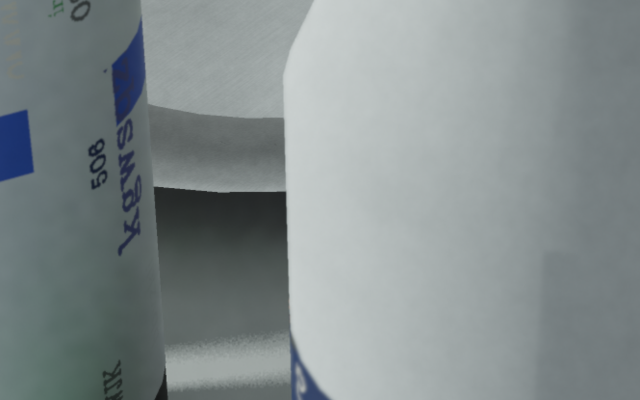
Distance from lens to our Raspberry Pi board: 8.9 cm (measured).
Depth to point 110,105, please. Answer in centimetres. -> 41.3 cm
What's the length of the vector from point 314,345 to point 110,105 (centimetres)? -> 13.4 cm
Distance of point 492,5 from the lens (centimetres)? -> 25.2 cm
